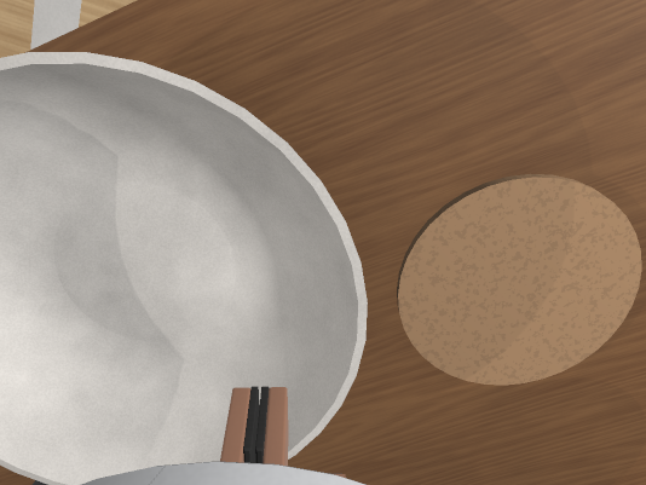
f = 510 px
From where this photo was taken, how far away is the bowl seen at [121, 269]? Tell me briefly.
Roughly 20.3 cm from the viewpoint.

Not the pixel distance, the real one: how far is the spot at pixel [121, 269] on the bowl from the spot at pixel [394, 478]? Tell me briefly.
~17.1 cm

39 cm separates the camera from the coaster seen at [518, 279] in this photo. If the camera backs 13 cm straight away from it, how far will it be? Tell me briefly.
It works out to 52 cm.

